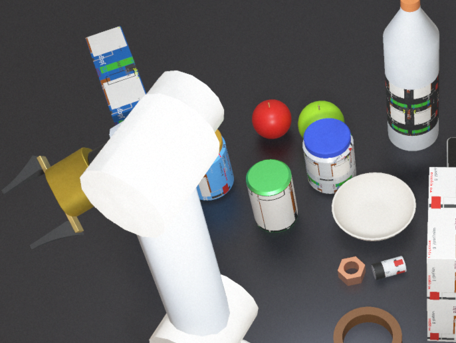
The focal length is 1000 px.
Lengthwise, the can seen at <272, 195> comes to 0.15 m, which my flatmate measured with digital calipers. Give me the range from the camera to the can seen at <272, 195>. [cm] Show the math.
Actual size: about 15.0 cm (from the question)
Endpoints: (265, 159), (279, 231)
Size in pixels = sqrt((279 - 265)^2 + (231 - 159)^2) = 73 px
Depth = focal length * actual size / size in pixels = 1000 * 15.0 / 73 = 205.5 cm
